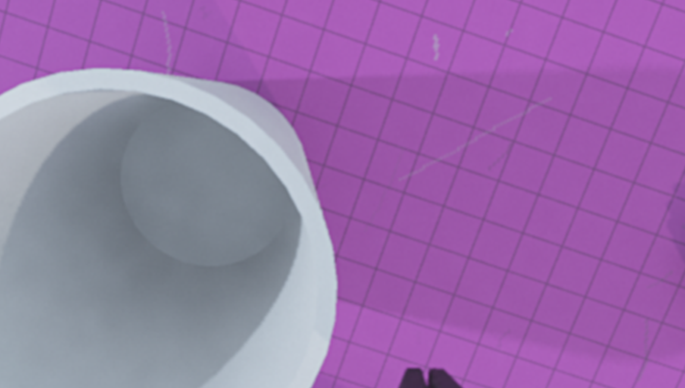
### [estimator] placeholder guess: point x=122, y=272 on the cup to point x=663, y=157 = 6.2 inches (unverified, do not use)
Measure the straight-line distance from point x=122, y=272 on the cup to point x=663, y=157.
Approximately 5.2 inches.

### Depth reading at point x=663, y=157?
Approximately 8.3 inches.

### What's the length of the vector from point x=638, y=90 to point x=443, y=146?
Approximately 1.9 inches.

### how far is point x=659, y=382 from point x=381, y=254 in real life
Approximately 3.2 inches.

